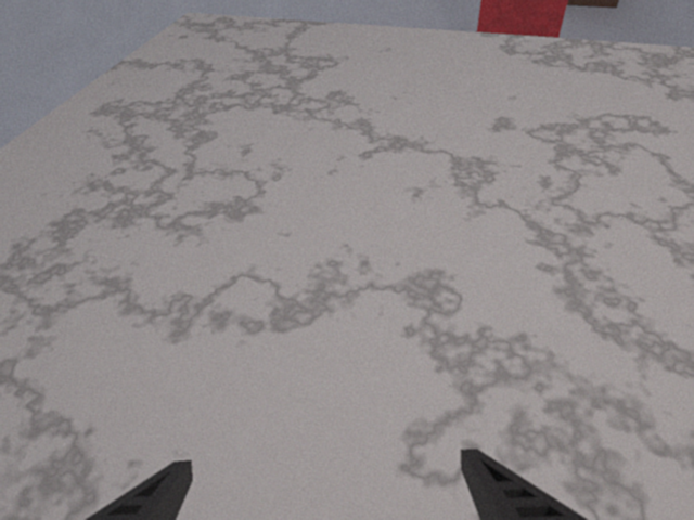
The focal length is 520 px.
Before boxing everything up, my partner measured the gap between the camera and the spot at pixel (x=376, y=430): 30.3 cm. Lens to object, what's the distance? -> 30.3 cm.
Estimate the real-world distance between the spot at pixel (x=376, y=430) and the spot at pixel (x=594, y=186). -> Roughly 30.4 cm.
